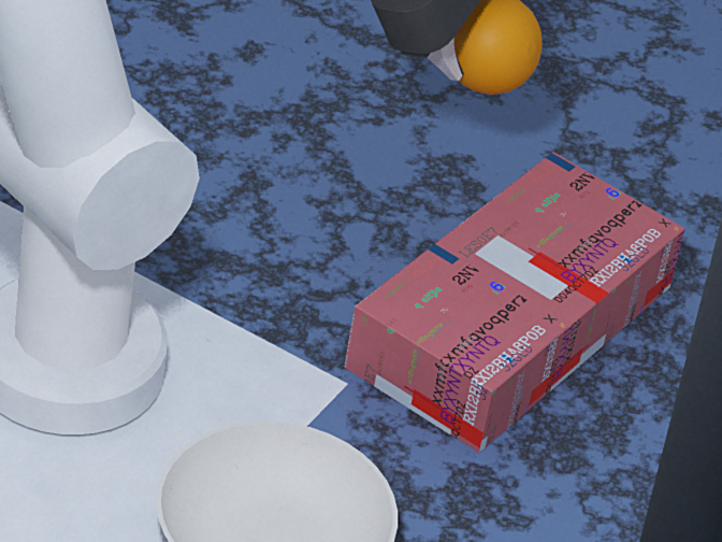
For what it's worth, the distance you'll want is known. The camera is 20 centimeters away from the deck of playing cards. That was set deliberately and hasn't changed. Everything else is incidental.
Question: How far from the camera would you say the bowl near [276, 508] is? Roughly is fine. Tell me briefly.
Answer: Estimated at 188 centimeters.

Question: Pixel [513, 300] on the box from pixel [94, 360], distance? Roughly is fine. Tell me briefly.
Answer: About 27 centimeters, straight-line.

